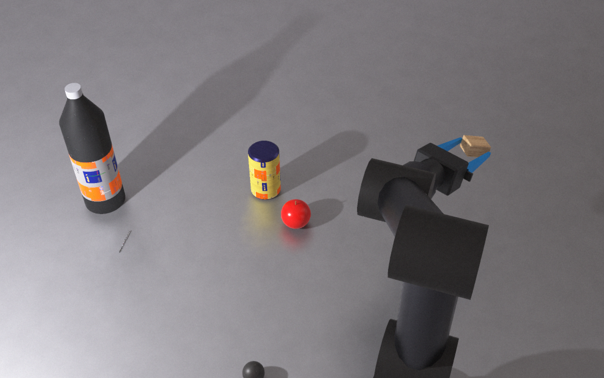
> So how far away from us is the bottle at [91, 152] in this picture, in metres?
1.48
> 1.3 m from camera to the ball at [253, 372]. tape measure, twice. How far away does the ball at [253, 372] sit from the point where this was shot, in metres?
1.3
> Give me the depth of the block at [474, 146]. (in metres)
1.49
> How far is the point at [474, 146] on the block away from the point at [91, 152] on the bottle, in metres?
0.76
